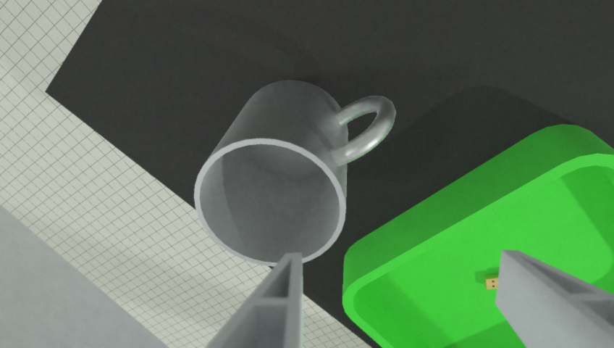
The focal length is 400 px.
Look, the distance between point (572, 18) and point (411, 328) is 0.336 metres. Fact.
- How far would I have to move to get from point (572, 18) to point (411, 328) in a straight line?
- 0.336 metres.
